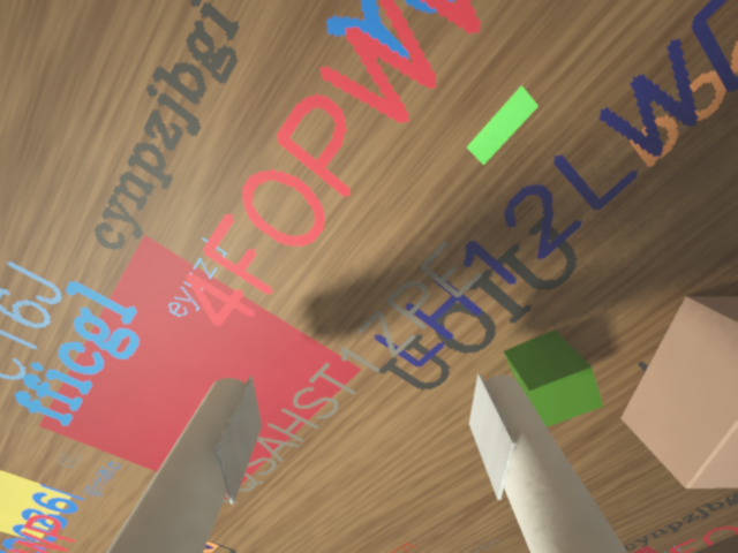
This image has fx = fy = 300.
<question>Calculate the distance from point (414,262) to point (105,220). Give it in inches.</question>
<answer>about 4.6 inches</answer>
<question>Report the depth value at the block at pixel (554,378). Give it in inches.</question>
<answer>about 4.8 inches</answer>
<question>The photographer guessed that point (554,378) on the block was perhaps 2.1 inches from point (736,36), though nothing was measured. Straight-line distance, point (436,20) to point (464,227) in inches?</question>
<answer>about 2.6 inches</answer>
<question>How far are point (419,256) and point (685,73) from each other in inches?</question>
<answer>about 4.1 inches</answer>
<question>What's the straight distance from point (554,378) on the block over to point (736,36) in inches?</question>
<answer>about 5 inches</answer>
